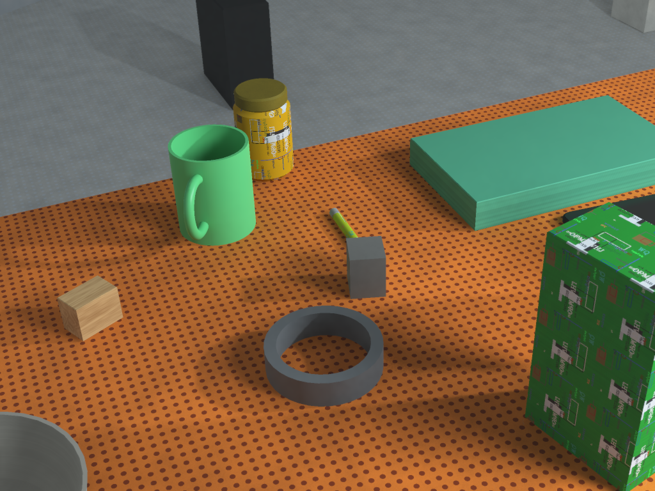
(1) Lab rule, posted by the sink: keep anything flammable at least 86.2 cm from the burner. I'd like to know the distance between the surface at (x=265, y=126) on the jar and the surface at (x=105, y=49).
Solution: It comes to 224.2 cm.
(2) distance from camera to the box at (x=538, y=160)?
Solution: The box at (x=538, y=160) sits about 95.7 cm away.
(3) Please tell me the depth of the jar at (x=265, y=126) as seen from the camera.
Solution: The jar at (x=265, y=126) sits about 96.3 cm away.
